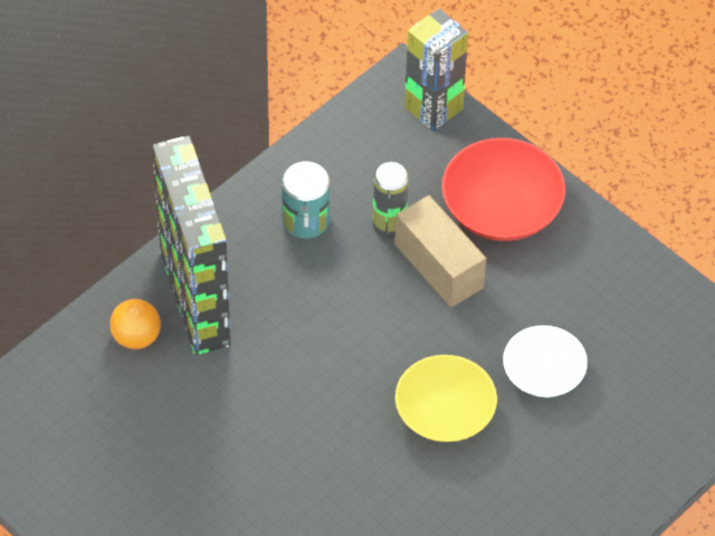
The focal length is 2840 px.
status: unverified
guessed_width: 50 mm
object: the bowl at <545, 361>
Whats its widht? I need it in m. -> ~0.12 meters
